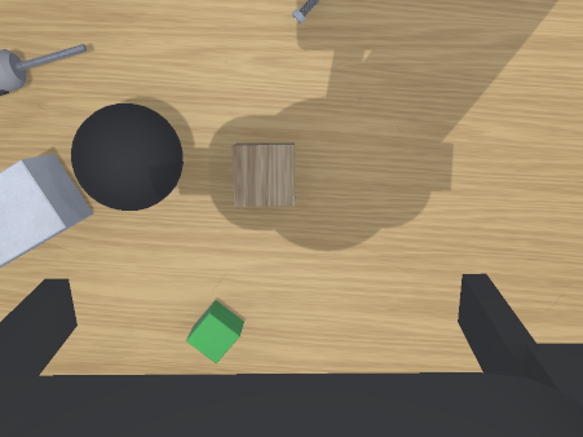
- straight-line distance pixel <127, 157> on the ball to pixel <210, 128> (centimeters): 6.4
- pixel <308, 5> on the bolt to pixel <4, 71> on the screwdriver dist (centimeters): 16.5
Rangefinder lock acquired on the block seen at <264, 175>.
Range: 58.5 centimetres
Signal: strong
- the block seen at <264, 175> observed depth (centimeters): 58.5
